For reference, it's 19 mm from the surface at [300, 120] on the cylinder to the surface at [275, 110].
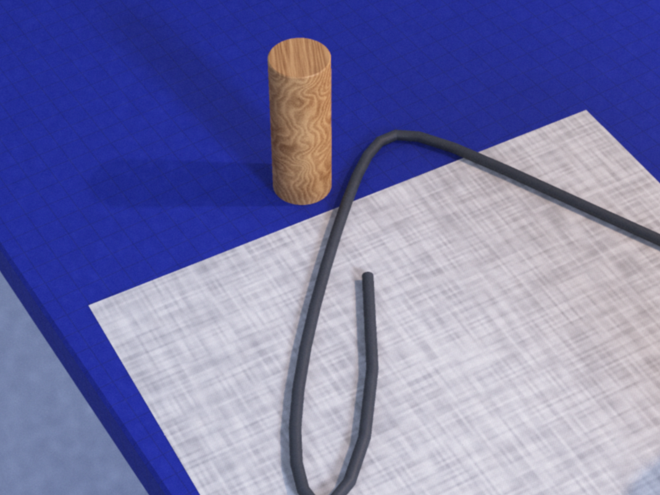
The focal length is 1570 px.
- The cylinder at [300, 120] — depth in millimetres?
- 1057 mm.
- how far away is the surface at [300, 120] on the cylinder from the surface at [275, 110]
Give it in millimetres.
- 19 mm.
